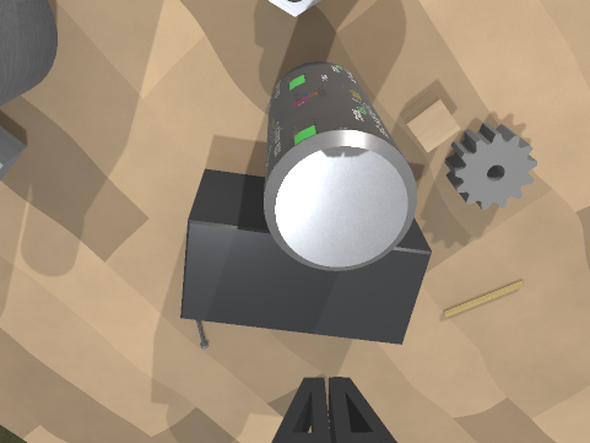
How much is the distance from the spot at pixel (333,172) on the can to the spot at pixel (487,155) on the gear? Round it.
Somewhere around 15 cm.
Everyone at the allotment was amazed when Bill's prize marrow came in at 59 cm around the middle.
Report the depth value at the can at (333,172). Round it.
Its depth is about 18 cm.
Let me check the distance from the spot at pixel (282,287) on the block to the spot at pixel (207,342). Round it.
Around 12 cm, point to point.
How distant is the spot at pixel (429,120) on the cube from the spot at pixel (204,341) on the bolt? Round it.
roughly 20 cm
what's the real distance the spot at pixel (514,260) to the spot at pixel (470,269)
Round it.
3 cm
